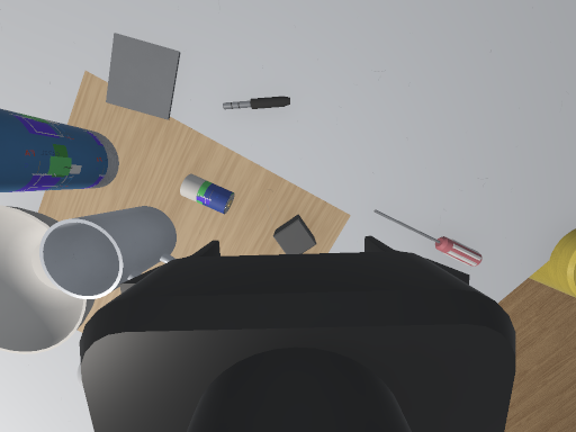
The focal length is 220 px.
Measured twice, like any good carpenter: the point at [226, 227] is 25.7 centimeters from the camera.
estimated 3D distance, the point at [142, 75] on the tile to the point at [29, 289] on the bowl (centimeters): 29.3
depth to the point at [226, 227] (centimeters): 25.7
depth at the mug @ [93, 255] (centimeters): 22.3
